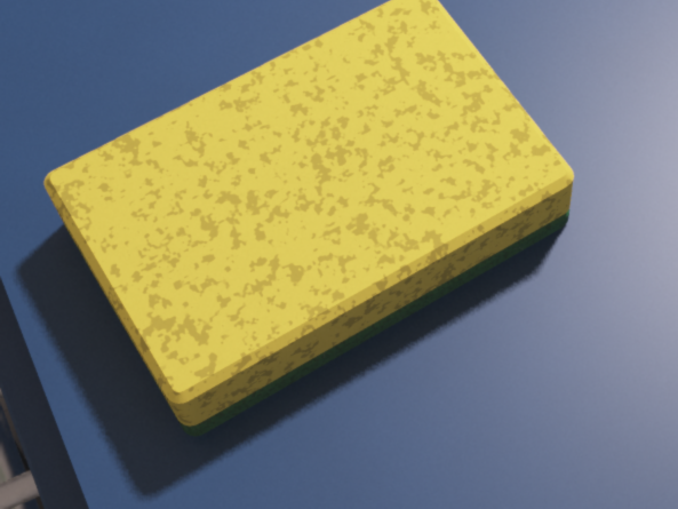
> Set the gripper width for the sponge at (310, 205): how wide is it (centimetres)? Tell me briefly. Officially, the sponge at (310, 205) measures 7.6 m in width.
It looks closer to 7.6 cm, so I'd double-check that 7.6 m.
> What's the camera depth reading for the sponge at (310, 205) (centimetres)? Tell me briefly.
I'd estimate 35 cm.
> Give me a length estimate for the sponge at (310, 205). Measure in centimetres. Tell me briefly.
It measures roughly 11.4 cm.
